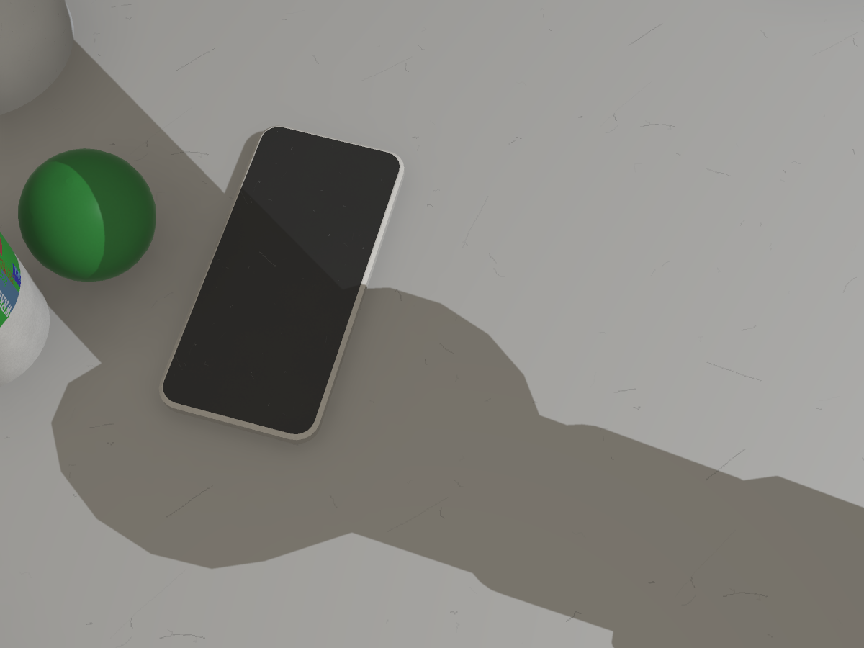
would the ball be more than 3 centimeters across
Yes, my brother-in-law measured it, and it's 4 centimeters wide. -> Yes.
